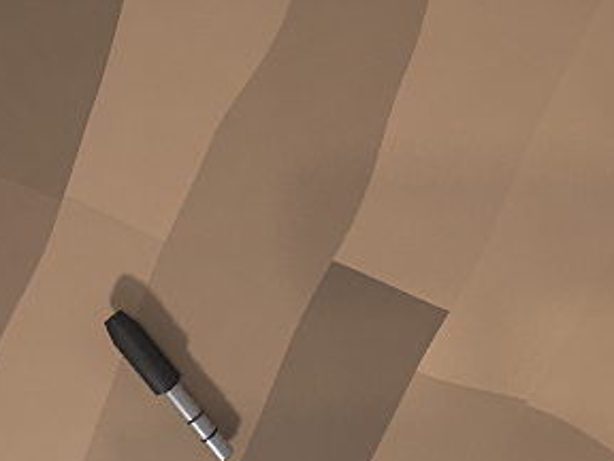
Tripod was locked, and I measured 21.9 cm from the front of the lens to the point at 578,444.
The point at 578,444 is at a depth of 21.9 cm.
